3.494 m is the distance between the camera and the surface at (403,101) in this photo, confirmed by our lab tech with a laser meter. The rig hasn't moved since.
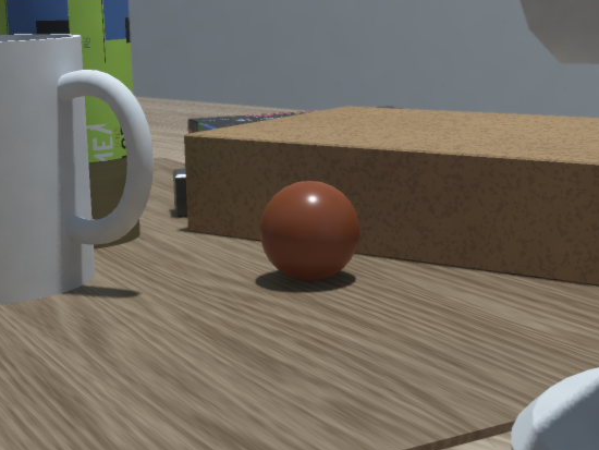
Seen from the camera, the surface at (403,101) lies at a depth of 3.494 m.
